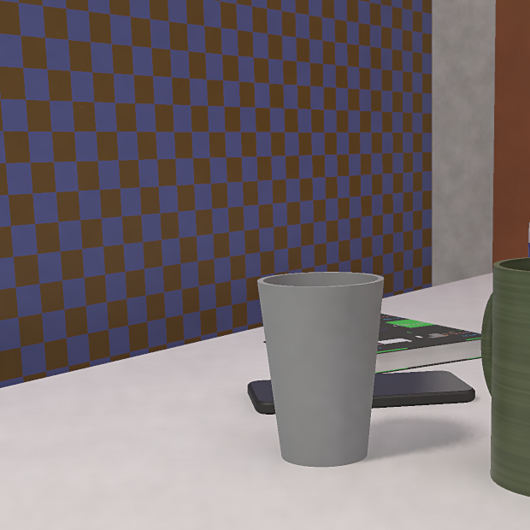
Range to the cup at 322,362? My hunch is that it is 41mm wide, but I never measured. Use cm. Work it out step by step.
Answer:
Physical size ≈ 5.6 cm
Edge pixels: (269, 369), (374, 369)
Size in pixels = 374 − 269 = 105 px
Focal length ≈ 1070 px
Depth = focal length × physical size ÷ size in pixels = 1070 × 5.6 ÷ 105 = 57.1 cm
